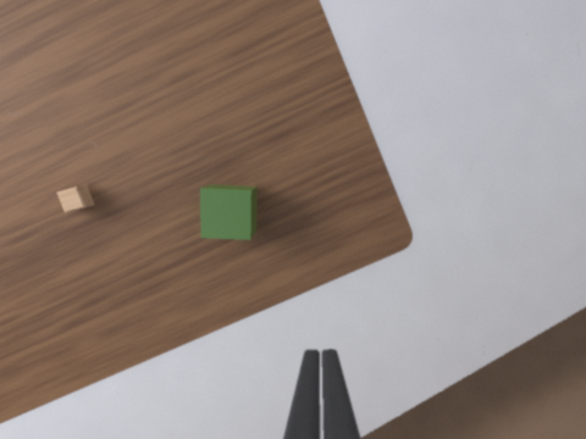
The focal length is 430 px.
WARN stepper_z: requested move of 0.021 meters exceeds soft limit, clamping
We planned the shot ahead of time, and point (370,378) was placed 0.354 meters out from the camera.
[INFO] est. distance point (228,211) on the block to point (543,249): 0.248 meters
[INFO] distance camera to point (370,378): 0.354 meters
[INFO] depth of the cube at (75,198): 0.324 meters
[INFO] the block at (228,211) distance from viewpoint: 0.302 meters
